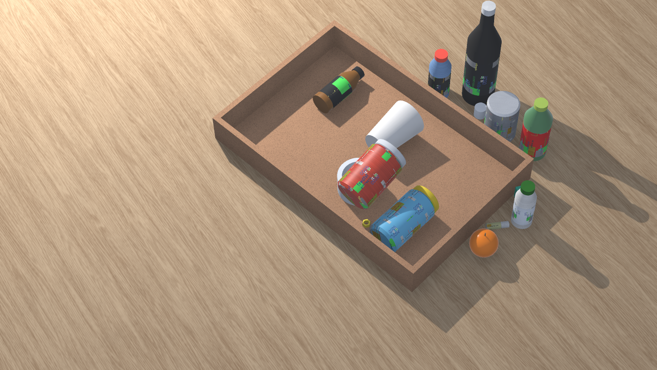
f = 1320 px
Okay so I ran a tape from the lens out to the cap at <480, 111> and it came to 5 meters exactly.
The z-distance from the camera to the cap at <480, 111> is 5 meters.
